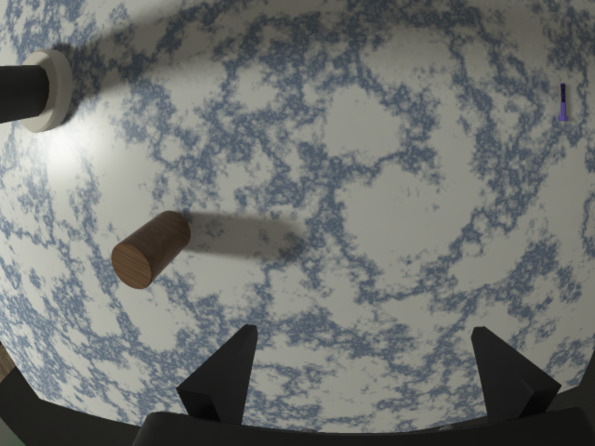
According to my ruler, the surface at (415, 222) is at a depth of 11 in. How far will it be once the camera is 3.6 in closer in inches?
7.4 in
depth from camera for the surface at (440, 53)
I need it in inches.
8.8 in
